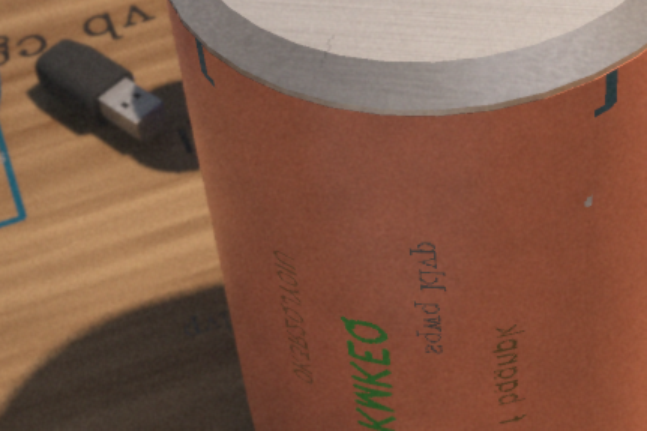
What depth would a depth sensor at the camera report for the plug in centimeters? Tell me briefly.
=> Close to 34.8 centimetres.
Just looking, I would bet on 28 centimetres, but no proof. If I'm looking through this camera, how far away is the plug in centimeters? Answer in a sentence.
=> That's 34.8 centimetres.
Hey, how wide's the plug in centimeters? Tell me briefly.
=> roughly 1.3 centimetres
